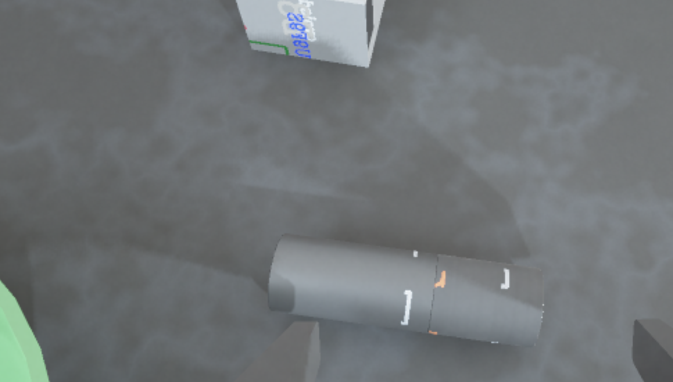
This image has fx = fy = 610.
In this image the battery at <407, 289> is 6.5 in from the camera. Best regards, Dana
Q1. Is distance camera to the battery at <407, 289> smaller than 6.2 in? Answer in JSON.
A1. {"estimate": false}

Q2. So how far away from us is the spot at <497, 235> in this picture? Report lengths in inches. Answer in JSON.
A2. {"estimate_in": 7.6}

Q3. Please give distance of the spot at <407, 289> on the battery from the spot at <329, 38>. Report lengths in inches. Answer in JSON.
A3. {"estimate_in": 3.8}

